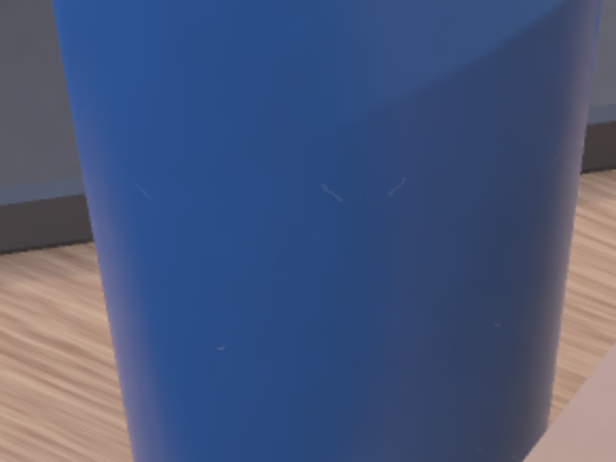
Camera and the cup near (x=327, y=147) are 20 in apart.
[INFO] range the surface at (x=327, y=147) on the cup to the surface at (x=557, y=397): 5 in
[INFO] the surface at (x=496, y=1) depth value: 20 in
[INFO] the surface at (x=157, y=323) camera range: 21 in
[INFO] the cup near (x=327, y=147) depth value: 20 in
